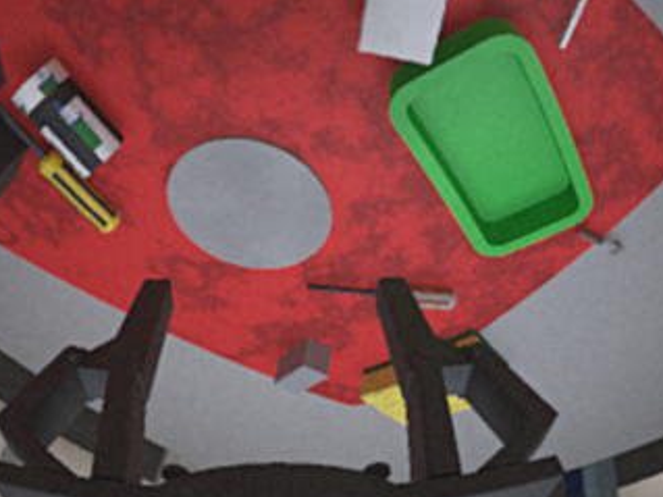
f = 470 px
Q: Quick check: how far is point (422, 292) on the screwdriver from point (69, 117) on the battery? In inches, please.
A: 9.2 in
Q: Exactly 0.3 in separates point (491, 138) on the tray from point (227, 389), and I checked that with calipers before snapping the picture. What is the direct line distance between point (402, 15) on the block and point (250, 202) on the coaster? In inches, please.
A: 5.7 in
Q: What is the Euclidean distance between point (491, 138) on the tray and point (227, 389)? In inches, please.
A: About 14.1 in, going by the photo. Is 0.3 in a typo?
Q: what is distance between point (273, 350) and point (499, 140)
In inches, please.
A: 10 in
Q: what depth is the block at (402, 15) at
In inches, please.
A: 6.2 in
